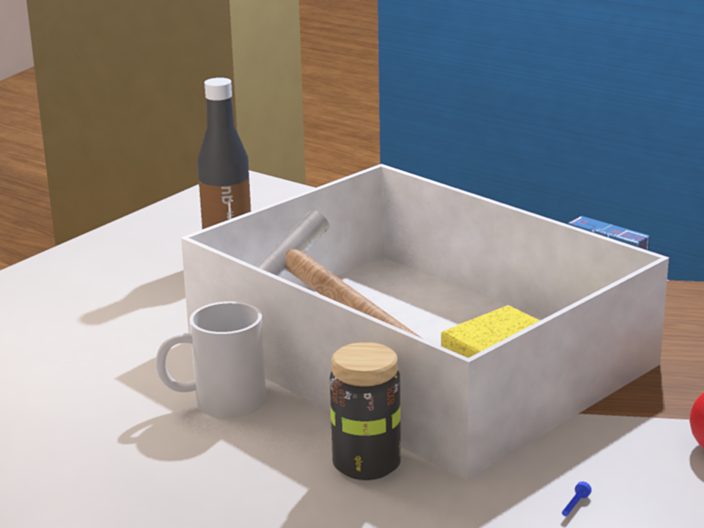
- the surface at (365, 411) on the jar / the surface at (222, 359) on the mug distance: 0.6 feet
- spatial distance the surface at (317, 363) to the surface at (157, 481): 0.7 feet
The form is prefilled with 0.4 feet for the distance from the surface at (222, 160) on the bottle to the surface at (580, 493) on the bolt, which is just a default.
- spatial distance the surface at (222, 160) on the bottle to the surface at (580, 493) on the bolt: 2 feet
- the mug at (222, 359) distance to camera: 4.4 feet
